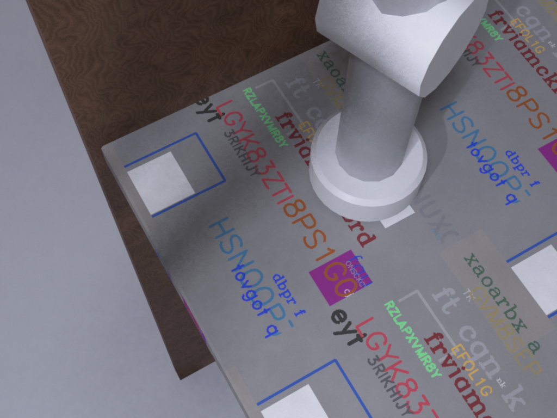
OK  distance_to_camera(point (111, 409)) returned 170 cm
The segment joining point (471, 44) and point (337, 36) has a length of 35.5 cm.
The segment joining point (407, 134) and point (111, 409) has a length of 118.6 cm.
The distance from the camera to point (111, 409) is 170 cm.
